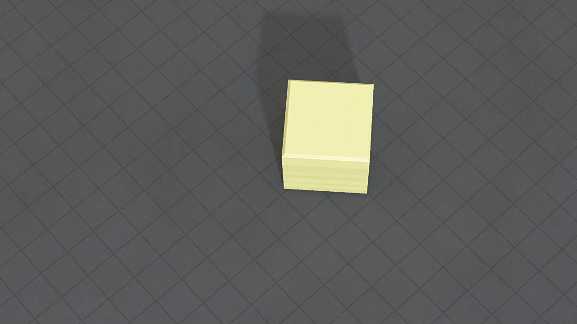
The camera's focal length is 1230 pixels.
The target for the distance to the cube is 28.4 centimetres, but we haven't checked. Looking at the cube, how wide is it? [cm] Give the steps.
Distance ≈ 38.2 cm
Edges: (283, 133), (370, 138)
Apparent size = √((370 - 283)² + (138 - 133)²) = 87 px
Physical size = distance · apparent size / focal length = 38.2 · 87 / 1230 = 2.7 cm
